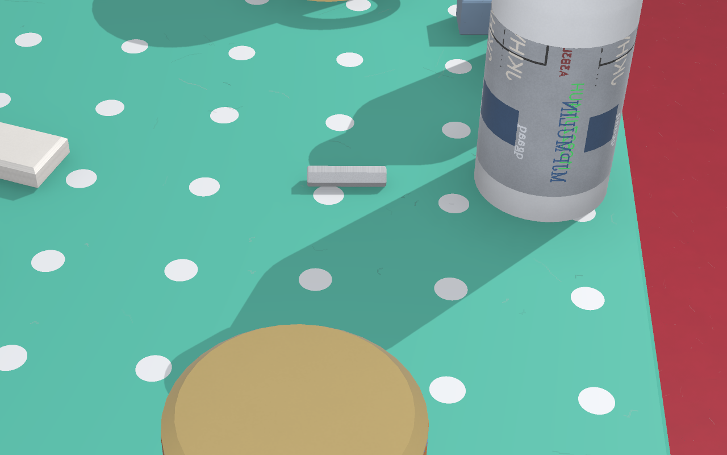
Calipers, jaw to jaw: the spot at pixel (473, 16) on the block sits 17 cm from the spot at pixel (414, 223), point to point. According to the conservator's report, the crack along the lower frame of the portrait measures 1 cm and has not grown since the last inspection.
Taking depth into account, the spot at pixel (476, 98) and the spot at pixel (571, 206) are 10.5 cm apart.
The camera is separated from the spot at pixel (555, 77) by 53.2 cm.
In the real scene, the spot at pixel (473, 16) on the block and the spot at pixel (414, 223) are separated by 17 cm, point to point.
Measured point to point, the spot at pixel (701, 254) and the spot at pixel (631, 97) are 43.5 cm apart.
